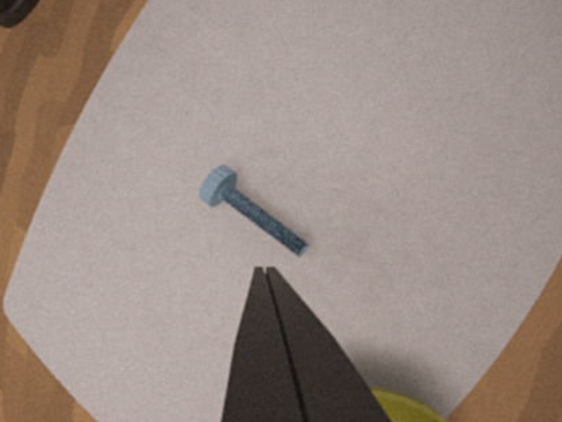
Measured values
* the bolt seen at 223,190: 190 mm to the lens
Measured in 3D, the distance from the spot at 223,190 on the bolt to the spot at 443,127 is 122 mm.
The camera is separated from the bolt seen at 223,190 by 190 mm.
